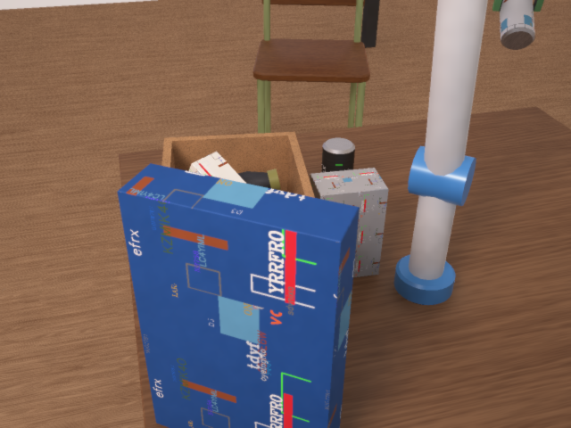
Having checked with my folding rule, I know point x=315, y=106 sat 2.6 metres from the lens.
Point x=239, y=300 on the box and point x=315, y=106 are 2.218 metres apart.
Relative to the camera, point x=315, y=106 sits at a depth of 2.6 metres.
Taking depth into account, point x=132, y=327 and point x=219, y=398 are 1.026 metres apart.
